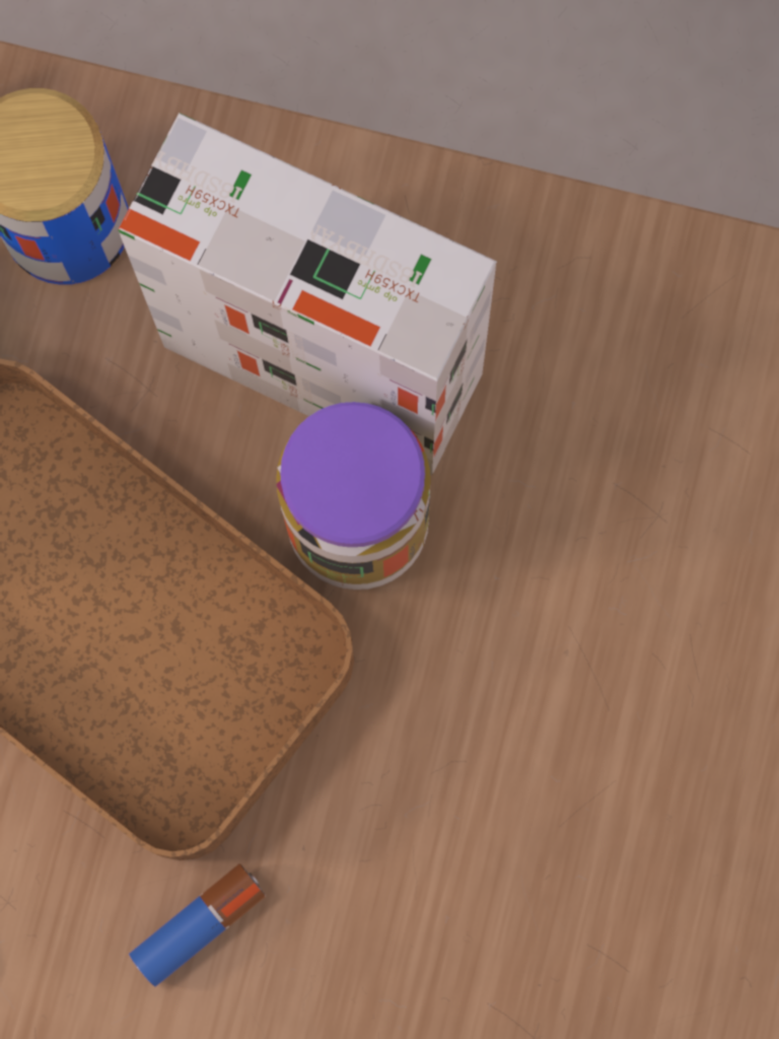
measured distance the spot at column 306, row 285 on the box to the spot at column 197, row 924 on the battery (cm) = 34
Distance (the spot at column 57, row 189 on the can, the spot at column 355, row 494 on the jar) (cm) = 21
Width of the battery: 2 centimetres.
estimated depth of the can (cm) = 115
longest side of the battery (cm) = 7
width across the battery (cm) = 2
